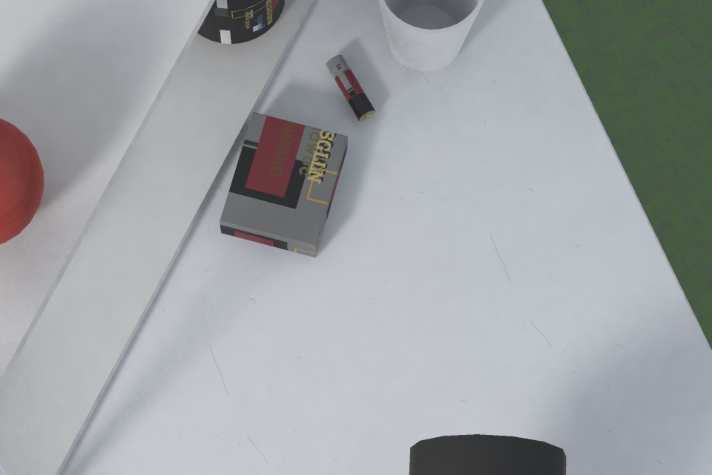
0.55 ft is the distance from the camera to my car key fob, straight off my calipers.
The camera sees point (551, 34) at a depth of 5 ft.
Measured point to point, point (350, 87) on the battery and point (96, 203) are 1 ft apart.
